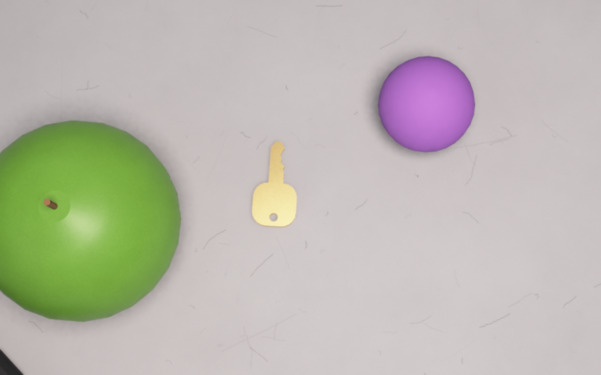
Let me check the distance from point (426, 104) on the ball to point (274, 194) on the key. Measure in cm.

8.2 centimeters.

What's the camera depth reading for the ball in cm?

37.8 centimeters.

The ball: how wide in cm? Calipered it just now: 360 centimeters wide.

360 centimeters can't be right. It looks like about 4.2 centimeters.

